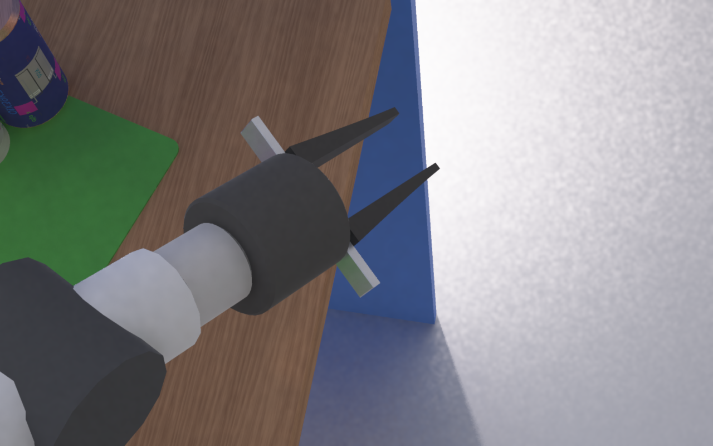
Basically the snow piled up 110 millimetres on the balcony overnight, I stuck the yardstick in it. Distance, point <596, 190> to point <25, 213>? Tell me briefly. The direct distance between point <596, 190> and point <25, 213> works out to 1212 millimetres.
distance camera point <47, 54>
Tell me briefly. The distance between the lens and point <47, 54> is 883 millimetres.
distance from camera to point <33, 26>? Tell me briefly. The z-distance from the camera to point <33, 26> is 856 millimetres.
